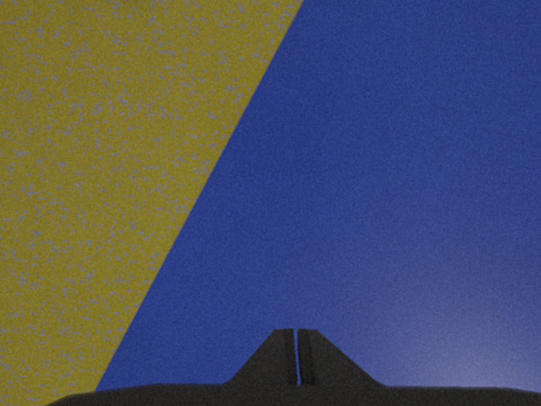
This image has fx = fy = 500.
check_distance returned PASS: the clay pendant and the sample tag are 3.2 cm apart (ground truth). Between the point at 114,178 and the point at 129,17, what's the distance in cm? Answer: about 6 cm
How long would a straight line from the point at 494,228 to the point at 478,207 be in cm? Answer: about 1.1 cm
